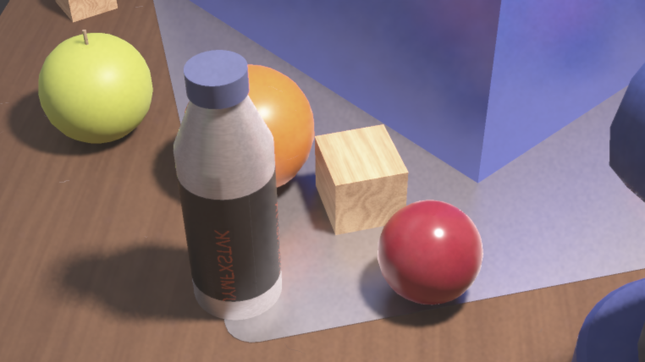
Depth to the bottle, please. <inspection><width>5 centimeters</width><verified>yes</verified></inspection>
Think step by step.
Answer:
Real size: about 5.0 cm (given)
Edges: (178, 188), (275, 181)
Apparent size = sqrt((275 - 178)^2 + (188 - 181)^2) = 97 px
Focal length: about 950 px
Distance from the camera = focal length * real size / apparent size = 950 * 5.0 / 97 = 49.0 cm
